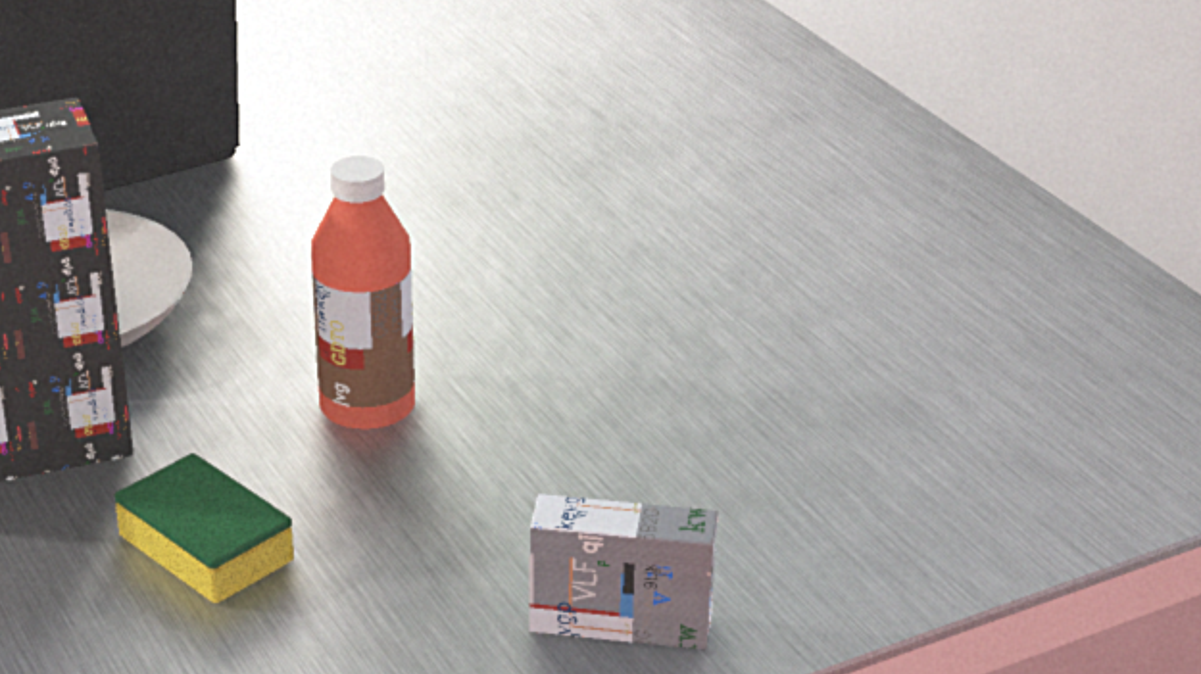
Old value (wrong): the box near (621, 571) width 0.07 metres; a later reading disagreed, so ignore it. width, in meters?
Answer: For the box near (621, 571), the width is 0.09 m.
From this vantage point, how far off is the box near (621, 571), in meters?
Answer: The distance between the lens and the box near (621, 571) is 1.178 m.
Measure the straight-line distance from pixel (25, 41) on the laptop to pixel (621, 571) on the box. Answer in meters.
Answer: The segment joining pixel (25, 41) on the laptop and pixel (621, 571) on the box has a length of 0.572 m.
